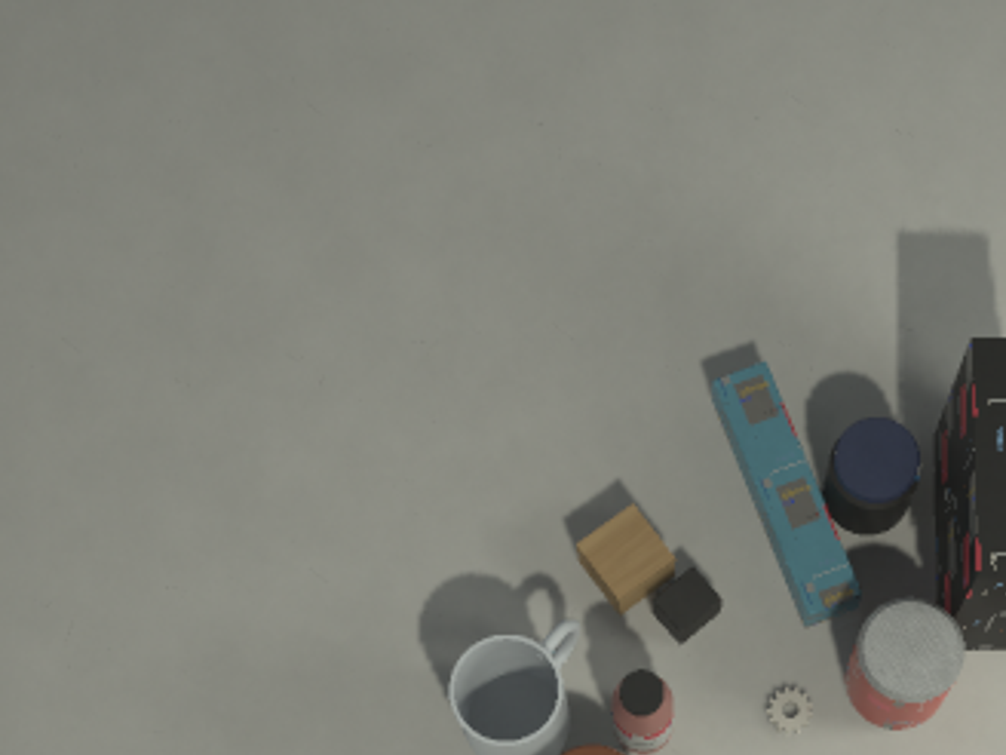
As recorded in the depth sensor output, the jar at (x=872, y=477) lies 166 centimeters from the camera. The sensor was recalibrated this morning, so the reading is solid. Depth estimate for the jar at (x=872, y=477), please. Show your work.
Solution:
Depth ≈ 166.0 cm (as stated)
Answer: 166.0 cm
